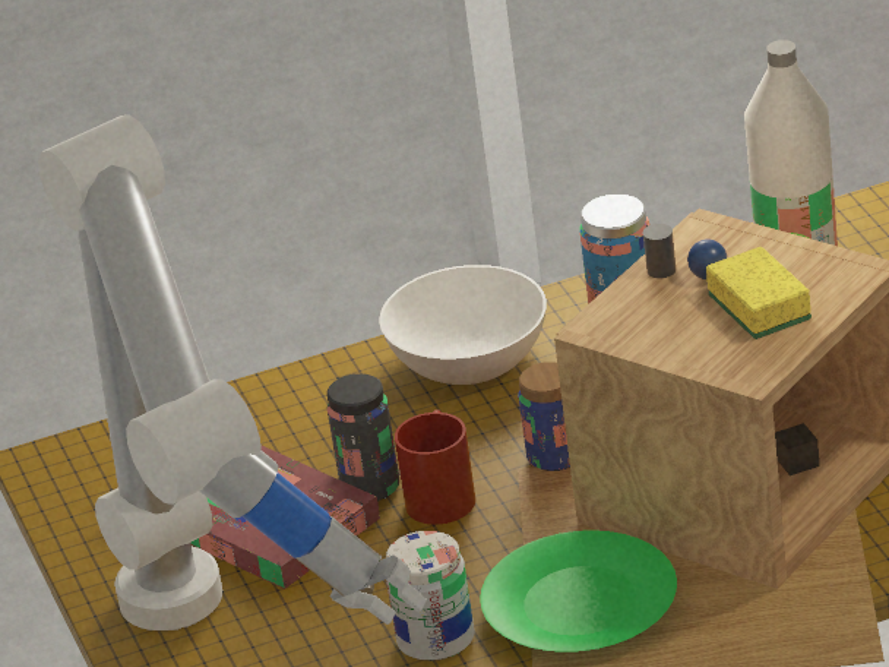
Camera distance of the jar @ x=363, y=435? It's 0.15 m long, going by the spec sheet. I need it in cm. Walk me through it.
Physical span = 15.0 cm (given)
Opposite edges: (352, 375), (371, 494)
Apparent span = sqrt((371 - 352)^2 + (494 - 375)^2) = 121 px
Focal length ≈ 3850 px
Distance from the camera = focal length * physical span / apparent span = 3850 * 15.0 / 121 = 477.3 cm
